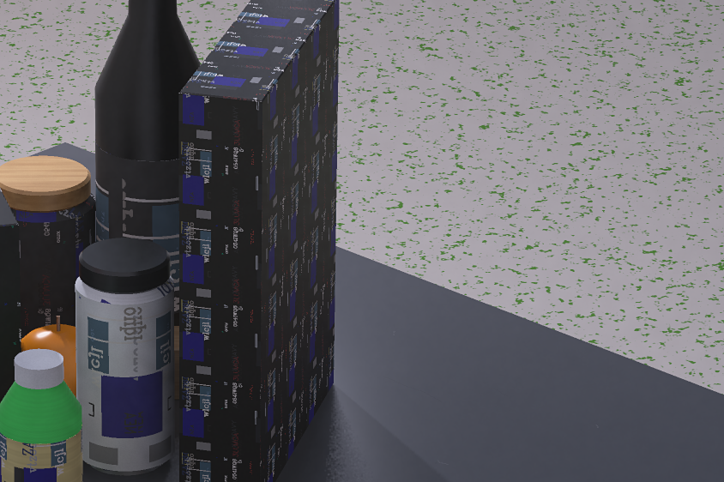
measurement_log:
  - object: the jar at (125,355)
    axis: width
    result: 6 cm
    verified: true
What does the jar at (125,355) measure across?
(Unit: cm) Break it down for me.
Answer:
Real size ≈ 6.0 cm (your figure)
Answer: 6.0 cm
